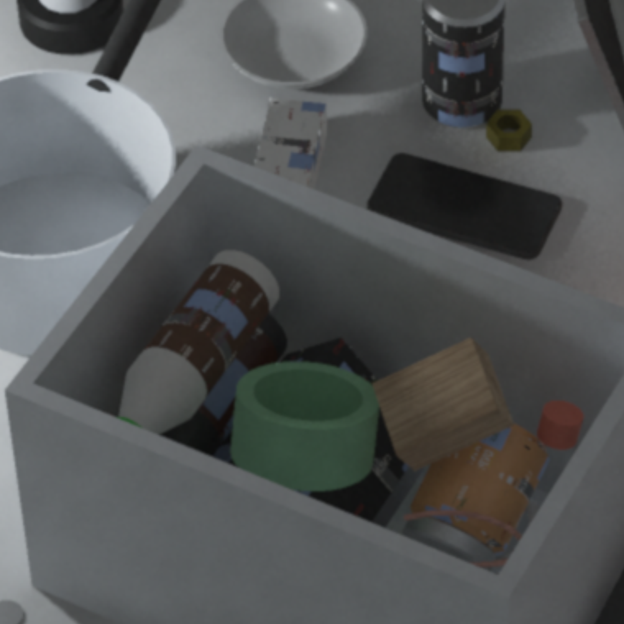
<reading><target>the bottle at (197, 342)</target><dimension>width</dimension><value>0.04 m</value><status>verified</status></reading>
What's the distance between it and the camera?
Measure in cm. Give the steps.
Real size: about 4.0 cm (from the question)
Endpoints: (164, 322), (227, 369)
Size in the image = sqrt((227 - 164)^2 + (369 - 322)^2) = 79 px
Focal length: about 3400 px
Depth = focal length * real size / size in the image = 3400 * 4.0 / 79 = 172.2 cm
